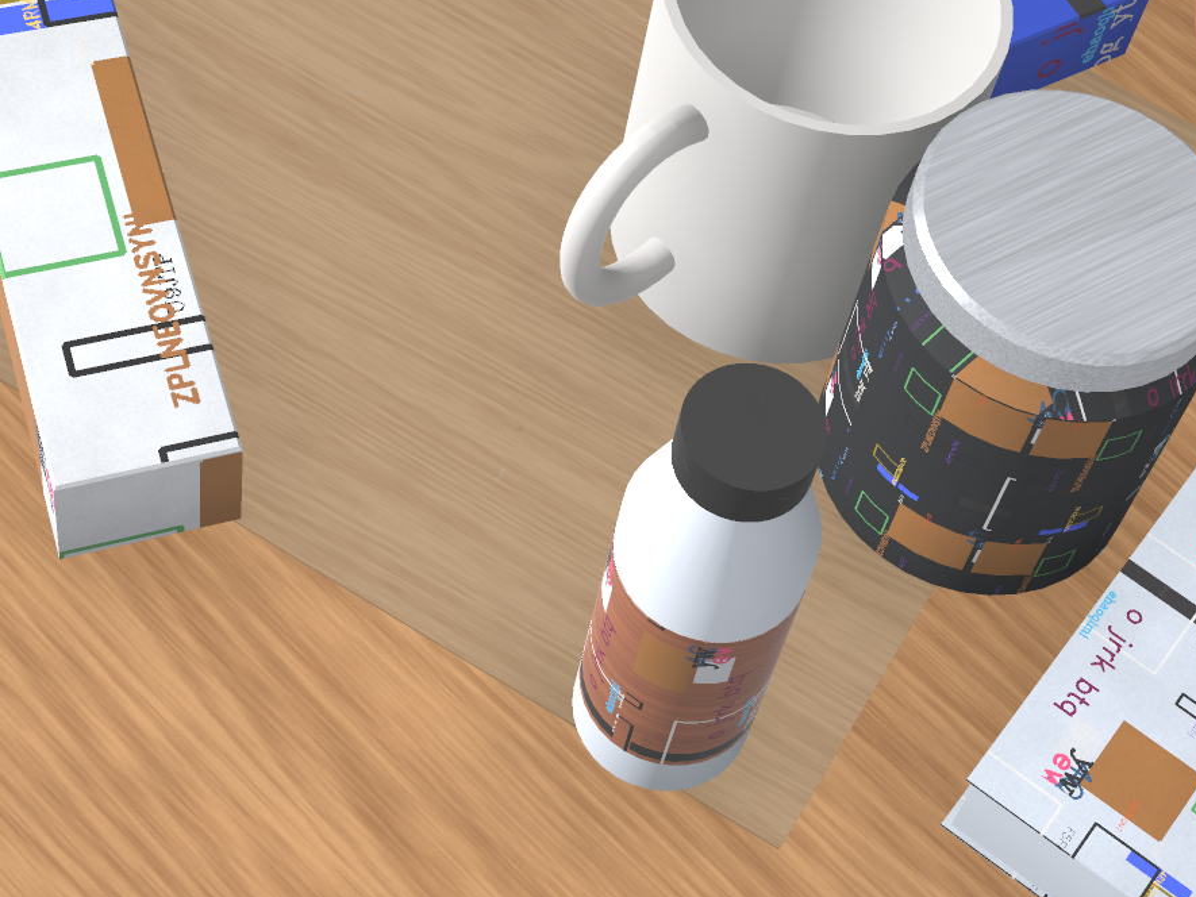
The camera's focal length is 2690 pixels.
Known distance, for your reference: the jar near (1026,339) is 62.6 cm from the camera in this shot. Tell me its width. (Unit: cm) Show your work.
Distance ≈ 62.6 cm (given)
Endpoints: (872, 255), (1173, 428)
Span in pixels = √((1173 - 872)² + (428 - 255)²) = 347 px
Actual span = distance · span in pixels / focal length = 62.6 · 347 / 2690 = 8.1 cm
